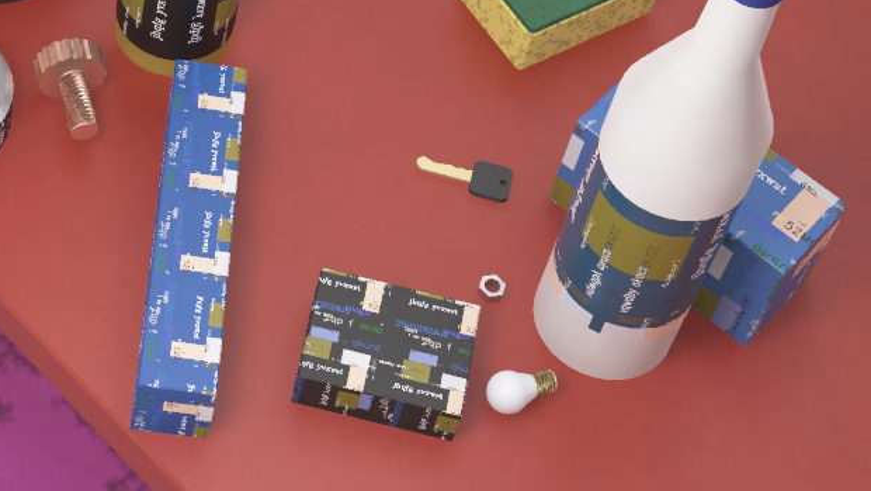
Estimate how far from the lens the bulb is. 1276 millimetres.
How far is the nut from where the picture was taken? 1327 millimetres.
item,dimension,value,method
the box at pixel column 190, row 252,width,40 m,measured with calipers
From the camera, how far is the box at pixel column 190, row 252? 1277 millimetres.
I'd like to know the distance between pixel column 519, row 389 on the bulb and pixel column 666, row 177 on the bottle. 165 millimetres.
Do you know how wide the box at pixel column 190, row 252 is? Roughly 40 millimetres. The 40 m figure must have the wrong number or unit.
